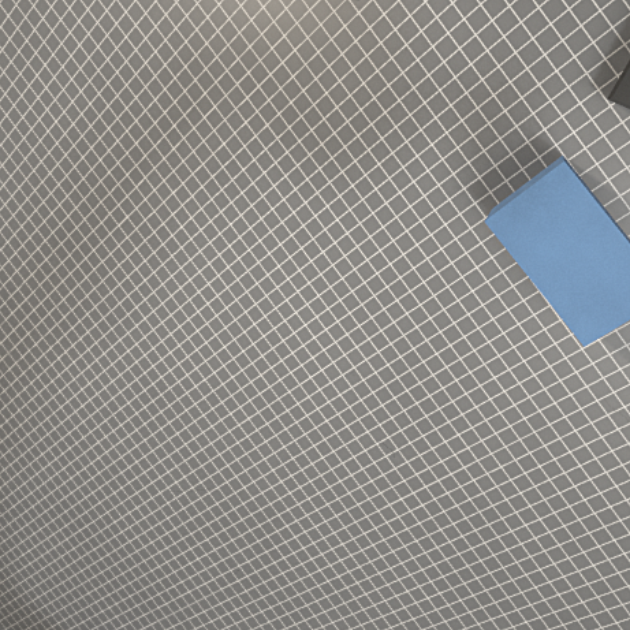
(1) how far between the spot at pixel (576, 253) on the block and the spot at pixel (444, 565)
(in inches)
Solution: Approx. 8.1 in.
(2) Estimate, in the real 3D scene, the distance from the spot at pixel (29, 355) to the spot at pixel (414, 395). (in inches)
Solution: Approx. 10.5 in.
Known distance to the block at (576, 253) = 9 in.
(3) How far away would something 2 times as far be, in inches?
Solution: 18 in.
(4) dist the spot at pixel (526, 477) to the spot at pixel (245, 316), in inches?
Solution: Approx. 6.4 in.
